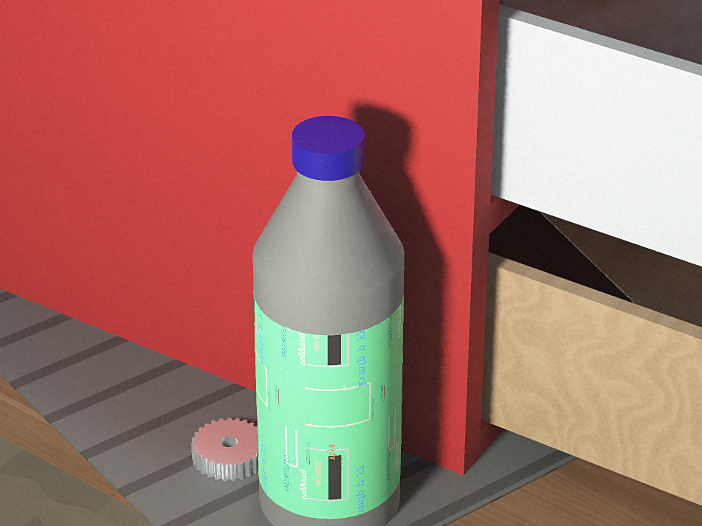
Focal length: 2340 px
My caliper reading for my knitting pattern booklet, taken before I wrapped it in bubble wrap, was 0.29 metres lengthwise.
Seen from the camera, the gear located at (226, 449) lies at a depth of 1.092 metres.
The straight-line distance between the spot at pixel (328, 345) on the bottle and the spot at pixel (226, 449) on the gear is 0.126 metres.
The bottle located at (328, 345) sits 0.989 metres from the camera.
